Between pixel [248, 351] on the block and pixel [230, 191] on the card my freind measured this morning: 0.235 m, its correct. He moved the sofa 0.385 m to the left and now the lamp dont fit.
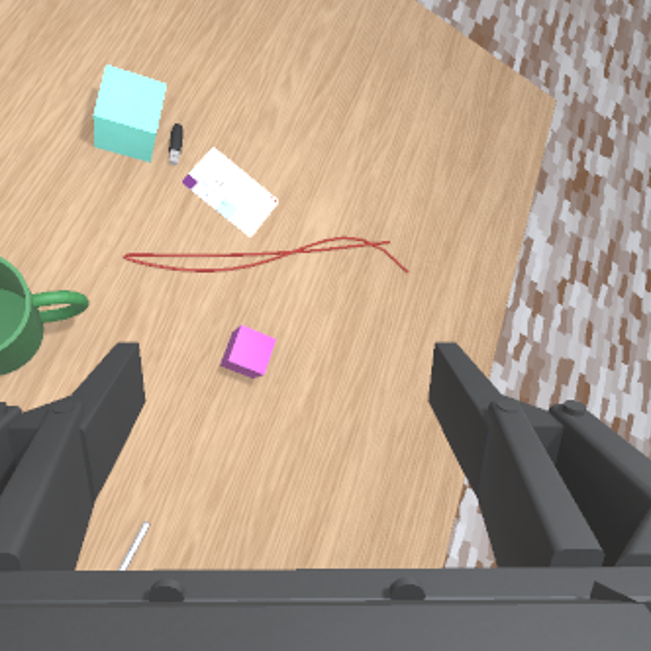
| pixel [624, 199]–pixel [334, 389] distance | 2.471 m. |
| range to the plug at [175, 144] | 0.664 m. |
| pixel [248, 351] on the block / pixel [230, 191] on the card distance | 0.235 m. |
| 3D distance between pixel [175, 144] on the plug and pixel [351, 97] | 0.311 m. |
